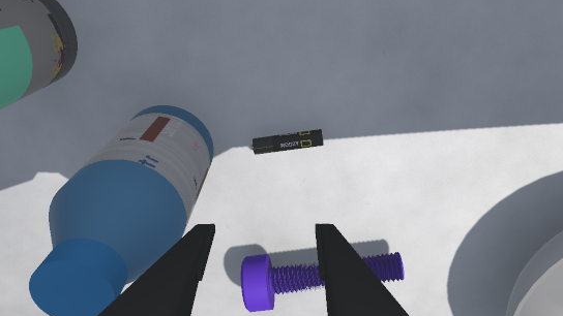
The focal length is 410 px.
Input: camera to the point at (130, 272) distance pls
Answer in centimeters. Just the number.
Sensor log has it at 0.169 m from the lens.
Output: 16.9
